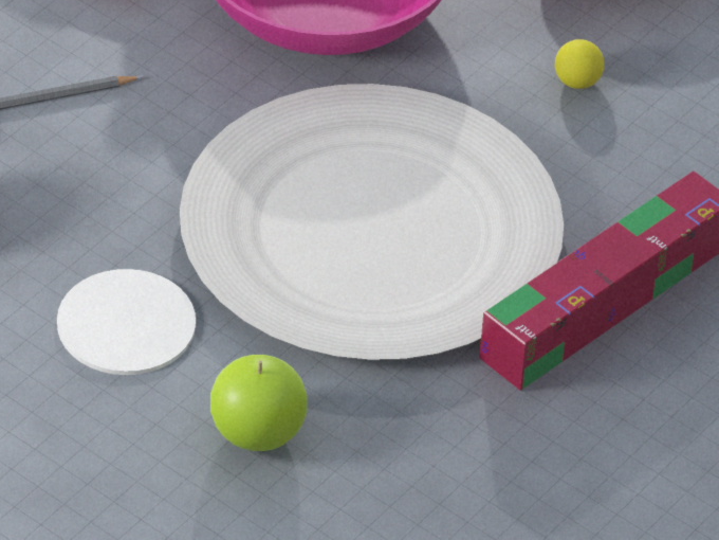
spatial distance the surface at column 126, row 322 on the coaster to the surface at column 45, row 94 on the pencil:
0.7 feet
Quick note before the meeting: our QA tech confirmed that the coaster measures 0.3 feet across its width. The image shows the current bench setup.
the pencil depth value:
10.4 feet
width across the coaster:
0.3 feet
